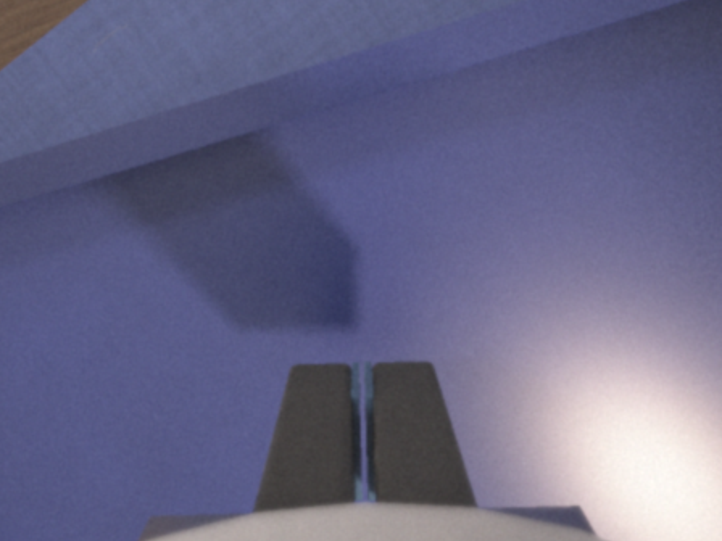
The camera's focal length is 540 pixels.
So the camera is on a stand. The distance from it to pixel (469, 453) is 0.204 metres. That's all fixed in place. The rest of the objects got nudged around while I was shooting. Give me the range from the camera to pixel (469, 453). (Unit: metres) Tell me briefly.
The depth at pixel (469, 453) is 0.204 metres.
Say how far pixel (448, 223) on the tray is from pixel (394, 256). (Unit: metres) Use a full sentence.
As the crow flies, pixel (448, 223) on the tray to pixel (394, 256) is 0.021 metres.
